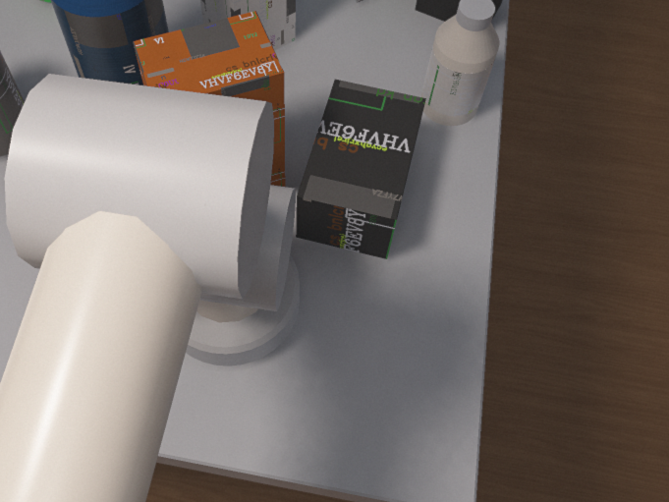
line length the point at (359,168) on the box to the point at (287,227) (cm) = 12.3
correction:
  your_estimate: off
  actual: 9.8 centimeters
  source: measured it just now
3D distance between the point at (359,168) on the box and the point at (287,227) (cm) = 9.8
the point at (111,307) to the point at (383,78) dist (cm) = 41.9
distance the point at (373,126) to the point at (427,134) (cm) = 8.1
